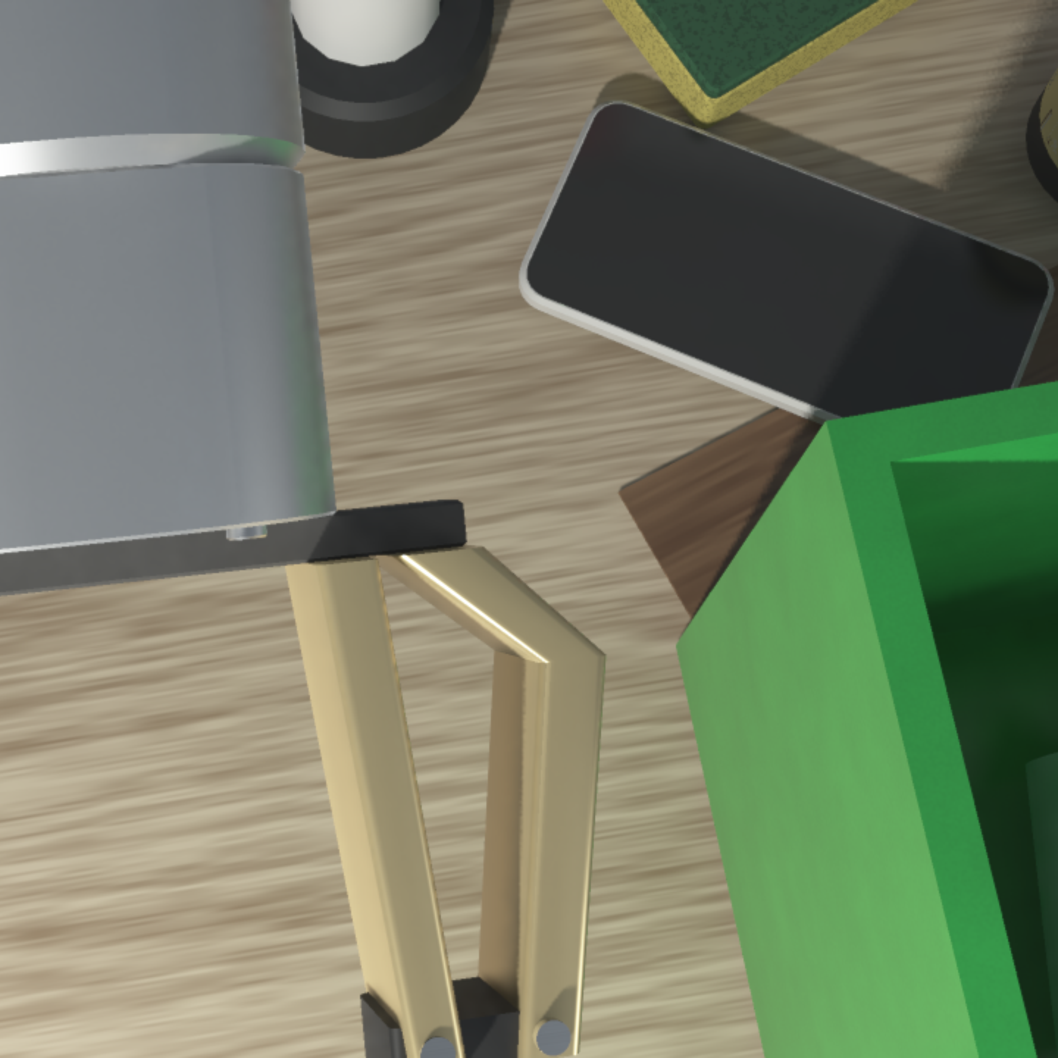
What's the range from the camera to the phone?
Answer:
~652 mm
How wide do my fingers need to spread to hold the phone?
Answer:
~72 mm
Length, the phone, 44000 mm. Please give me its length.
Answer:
I think there's been a mix-up: it looks like 147 mm, not 44000 mm.
